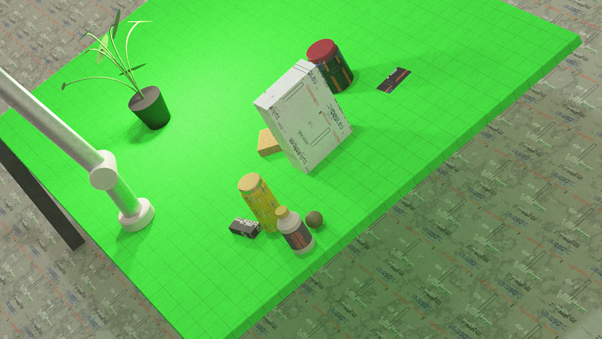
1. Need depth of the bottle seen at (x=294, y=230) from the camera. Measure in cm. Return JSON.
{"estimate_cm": 302}
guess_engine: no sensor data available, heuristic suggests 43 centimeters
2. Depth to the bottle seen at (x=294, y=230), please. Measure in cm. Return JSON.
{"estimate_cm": 302}
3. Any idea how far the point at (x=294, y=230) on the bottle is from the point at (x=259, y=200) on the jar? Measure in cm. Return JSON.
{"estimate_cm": 13}
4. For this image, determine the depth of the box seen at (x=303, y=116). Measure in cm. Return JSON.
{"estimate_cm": 320}
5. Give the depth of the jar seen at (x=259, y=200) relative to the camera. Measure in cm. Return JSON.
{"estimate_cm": 309}
